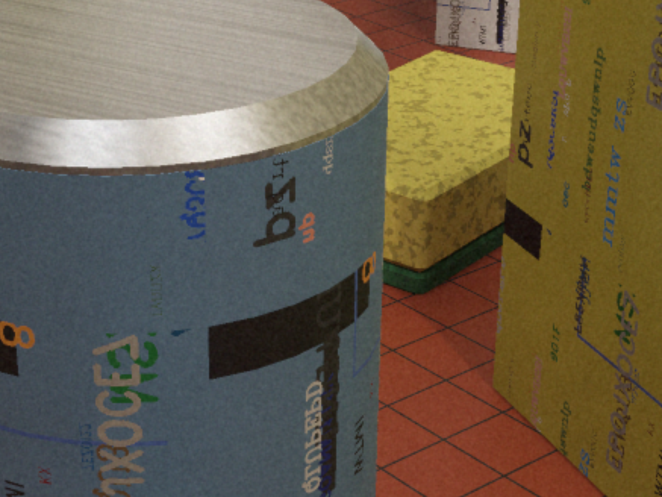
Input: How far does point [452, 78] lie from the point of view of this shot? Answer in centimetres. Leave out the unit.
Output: 47.3
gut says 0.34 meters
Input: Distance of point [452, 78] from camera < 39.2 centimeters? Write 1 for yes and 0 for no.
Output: 0
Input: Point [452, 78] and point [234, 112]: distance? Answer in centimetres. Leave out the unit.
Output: 29.2
